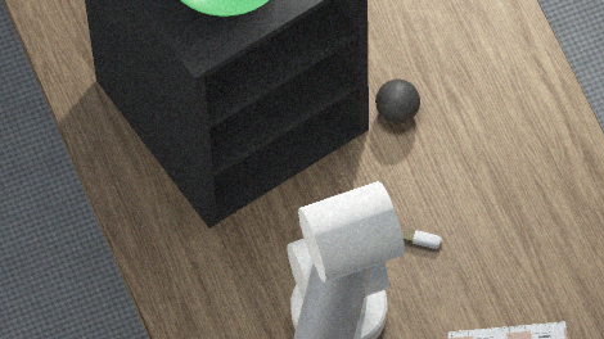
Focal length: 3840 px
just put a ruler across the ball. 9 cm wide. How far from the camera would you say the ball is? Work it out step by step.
True span ≈ 9.0 cm (your figure)
Endpoints: (375, 101), (419, 101)
Apparent span = 419 - 375 = 44 px
Depth = focal length × true span / apparent span = 3840 × 9.0 / 44 = 785.5 cm
